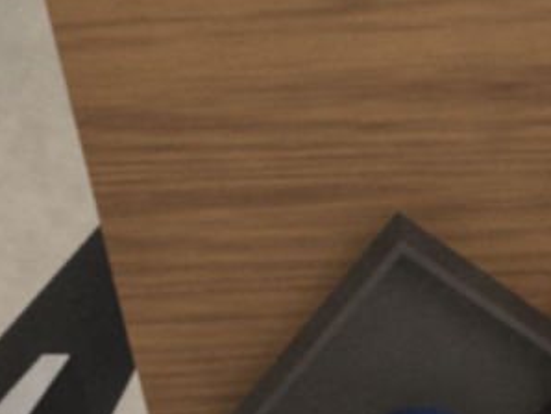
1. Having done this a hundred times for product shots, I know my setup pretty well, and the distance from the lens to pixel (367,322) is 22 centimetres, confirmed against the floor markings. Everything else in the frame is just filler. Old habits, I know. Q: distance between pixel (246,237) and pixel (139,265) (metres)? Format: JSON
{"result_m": 0.036}
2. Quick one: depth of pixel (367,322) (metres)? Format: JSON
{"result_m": 0.22}
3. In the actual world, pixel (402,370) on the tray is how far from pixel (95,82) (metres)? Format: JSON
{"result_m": 0.131}
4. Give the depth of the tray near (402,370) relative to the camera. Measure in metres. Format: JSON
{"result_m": 0.225}
